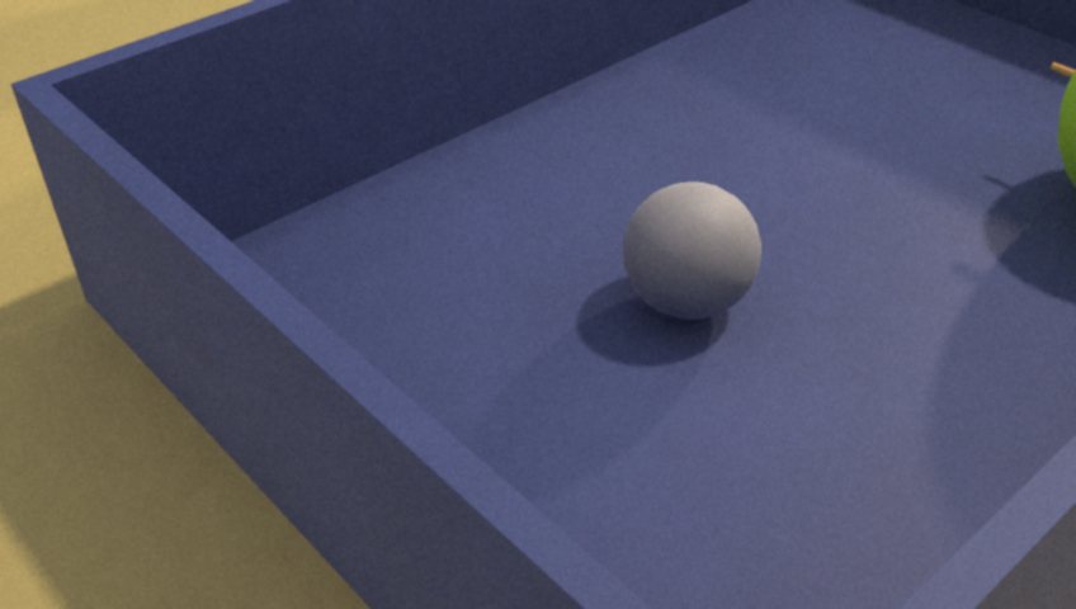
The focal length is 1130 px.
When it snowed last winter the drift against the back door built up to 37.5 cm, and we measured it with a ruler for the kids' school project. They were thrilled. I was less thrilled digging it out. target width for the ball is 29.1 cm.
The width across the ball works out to 3.8 cm.
